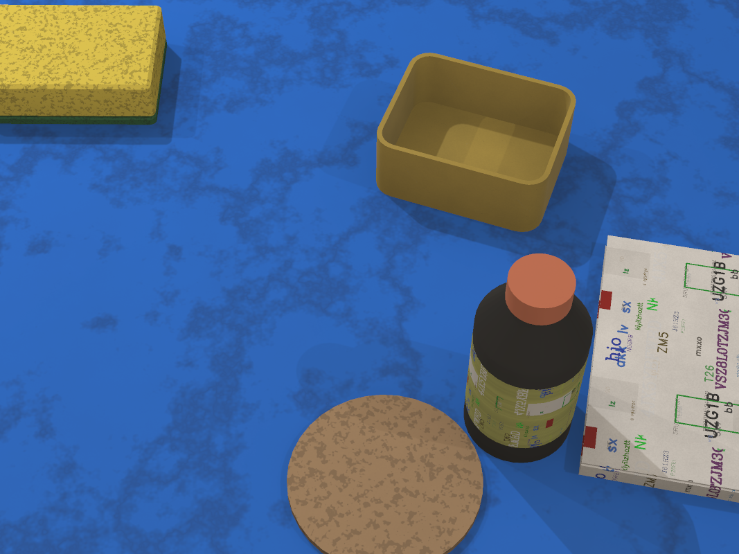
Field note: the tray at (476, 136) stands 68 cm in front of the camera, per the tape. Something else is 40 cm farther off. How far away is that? 108 cm
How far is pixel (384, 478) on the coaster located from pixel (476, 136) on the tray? Roughly 20.2 cm
